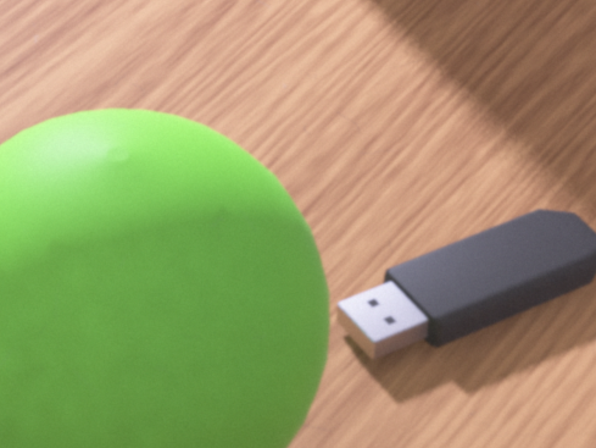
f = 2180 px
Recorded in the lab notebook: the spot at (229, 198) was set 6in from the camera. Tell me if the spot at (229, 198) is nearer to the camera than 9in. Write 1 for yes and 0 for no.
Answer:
1
